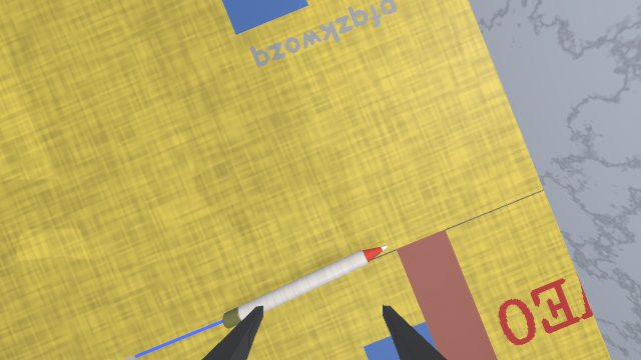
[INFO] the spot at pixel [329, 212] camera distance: 18.2 centimeters
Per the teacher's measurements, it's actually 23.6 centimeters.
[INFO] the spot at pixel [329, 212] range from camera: 23.6 centimeters
